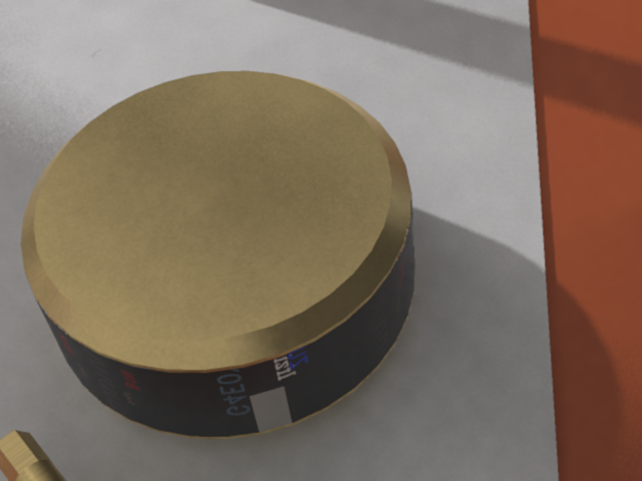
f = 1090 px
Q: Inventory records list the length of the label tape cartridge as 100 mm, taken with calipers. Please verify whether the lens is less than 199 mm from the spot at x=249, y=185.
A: no
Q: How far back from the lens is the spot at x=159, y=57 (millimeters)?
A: around 318 mm
